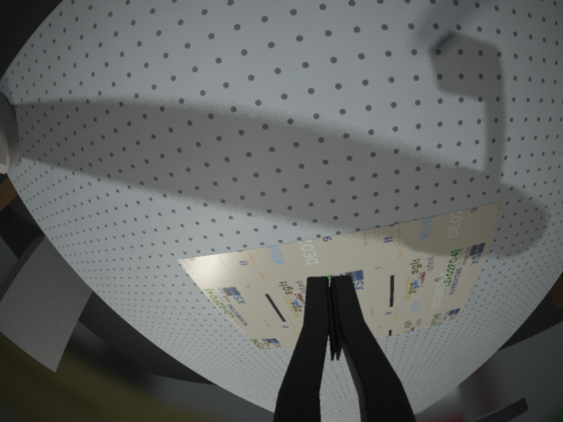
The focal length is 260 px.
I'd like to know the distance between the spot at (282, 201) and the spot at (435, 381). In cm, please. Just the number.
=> 71.5
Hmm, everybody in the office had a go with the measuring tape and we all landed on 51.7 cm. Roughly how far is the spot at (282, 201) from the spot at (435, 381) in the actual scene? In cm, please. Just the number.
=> 51.7
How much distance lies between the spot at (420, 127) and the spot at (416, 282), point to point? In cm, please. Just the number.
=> 11.6
